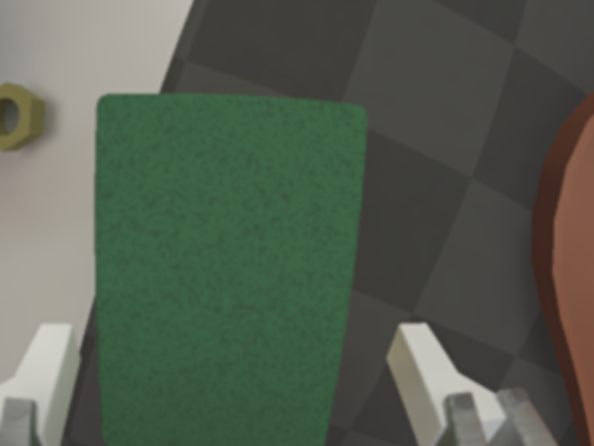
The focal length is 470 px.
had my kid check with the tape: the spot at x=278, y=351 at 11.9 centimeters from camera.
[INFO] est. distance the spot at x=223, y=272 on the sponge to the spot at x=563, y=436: 18 centimeters
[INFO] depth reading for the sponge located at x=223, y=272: 11.5 centimeters
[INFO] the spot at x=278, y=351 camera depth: 11.9 centimeters
